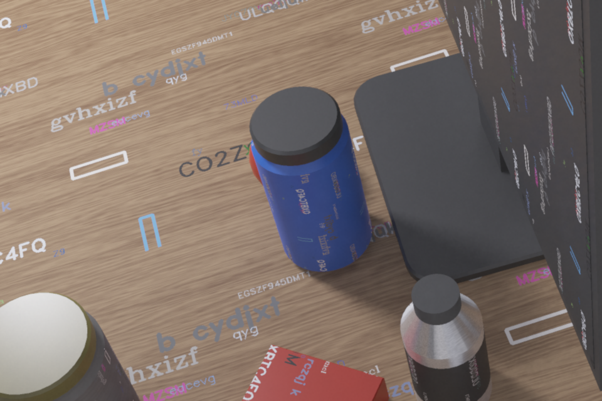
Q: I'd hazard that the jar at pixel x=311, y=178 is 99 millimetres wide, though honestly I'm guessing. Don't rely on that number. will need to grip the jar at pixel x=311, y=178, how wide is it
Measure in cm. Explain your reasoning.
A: Distance from the camera ~ 93.4 cm
Opposite edges: (266, 193), (357, 164)
Apparent span = sqrt((357 - 266)**2 + (193 - 164)**2) = 96 px
Focal length ~ 1330 px
Physical span = distance from the camera * apparent span / focal length = 93.4 * 96 / 1330 = 6.7 cm
